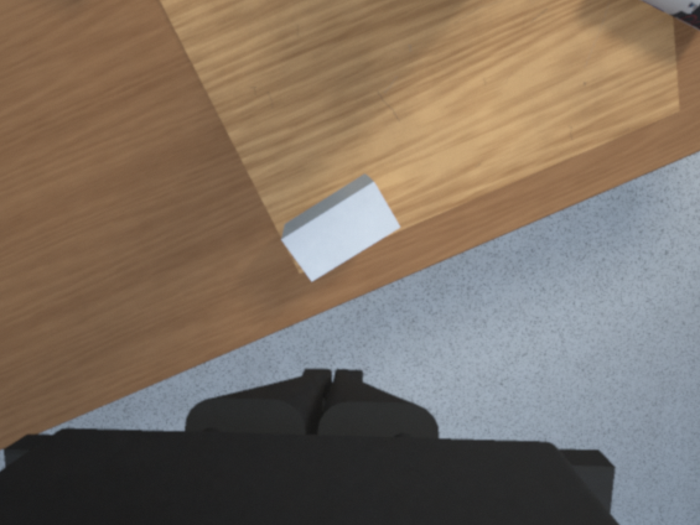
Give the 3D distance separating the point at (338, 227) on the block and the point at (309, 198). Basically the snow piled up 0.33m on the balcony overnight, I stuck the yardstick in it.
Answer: about 0.037m
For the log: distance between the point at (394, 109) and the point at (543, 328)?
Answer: about 1.145m
